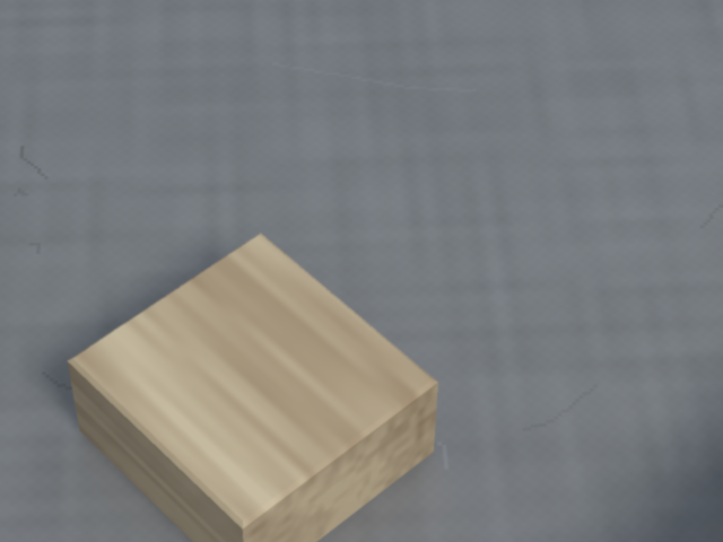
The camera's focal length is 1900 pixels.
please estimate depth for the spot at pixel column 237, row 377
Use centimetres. It's 29.5 centimeters away.
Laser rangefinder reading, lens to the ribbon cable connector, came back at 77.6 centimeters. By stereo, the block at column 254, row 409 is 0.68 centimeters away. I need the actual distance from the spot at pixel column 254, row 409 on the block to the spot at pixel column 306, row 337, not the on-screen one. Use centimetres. Just about 1.6 centimeters.
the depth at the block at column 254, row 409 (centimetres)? 0.68 centimeters can't be right. It looks like about 29.1 centimeters.
